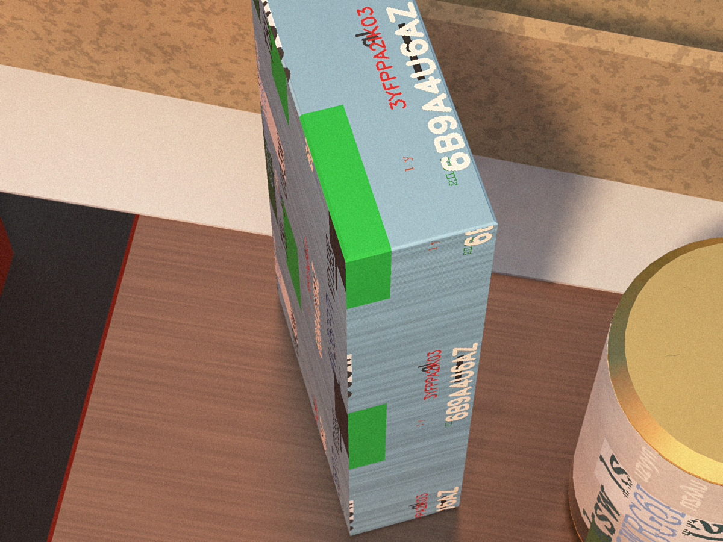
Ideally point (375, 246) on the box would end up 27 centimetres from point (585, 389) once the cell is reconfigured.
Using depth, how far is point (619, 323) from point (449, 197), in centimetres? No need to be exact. 9
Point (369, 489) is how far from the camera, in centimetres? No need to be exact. 53
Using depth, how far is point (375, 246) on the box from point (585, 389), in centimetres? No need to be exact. 20
